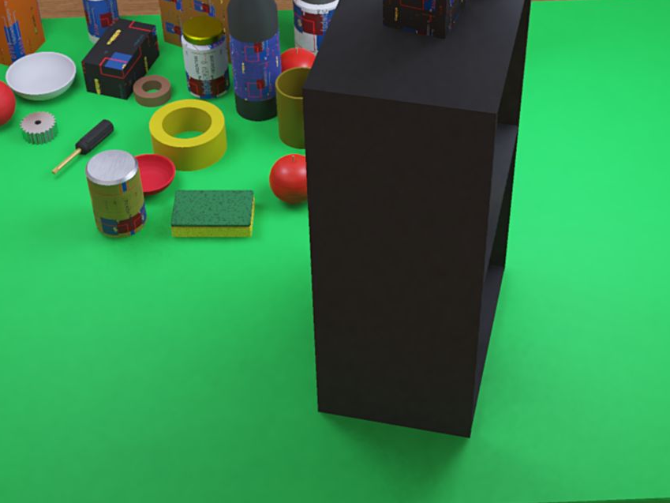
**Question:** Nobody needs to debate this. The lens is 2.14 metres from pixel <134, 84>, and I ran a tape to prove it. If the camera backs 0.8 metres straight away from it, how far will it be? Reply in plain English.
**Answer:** That comes to 2.94 metres.

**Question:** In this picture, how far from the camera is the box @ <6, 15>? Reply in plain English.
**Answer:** The depth is 2.13 metres.

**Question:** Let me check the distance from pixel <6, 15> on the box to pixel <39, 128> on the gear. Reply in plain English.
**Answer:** Straight line: 0.21 metres.

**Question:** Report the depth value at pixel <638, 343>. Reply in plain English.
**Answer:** The camera is 1.75 metres from pixel <638, 343>.

